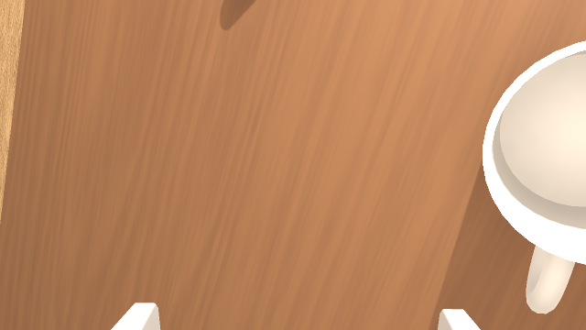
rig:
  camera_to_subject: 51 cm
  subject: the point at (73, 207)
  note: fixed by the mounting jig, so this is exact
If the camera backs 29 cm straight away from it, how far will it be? 80 cm
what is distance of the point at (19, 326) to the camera 58.4 cm
